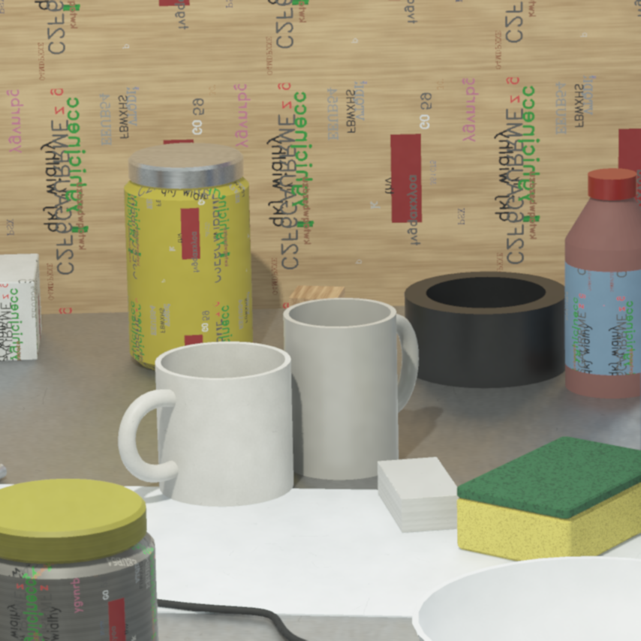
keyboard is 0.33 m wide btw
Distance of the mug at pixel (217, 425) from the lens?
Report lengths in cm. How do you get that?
Real size ≈ 10.2 cm
Edges: (120, 426), (291, 422)
Size in the image = √((291 - 120)² + (426 - 422)²) = 171 px
Focal length ≈ 3720 px
Distance = focal length × real size / size in the image = 3720 × 10.2 / 171 = 221.9 cm
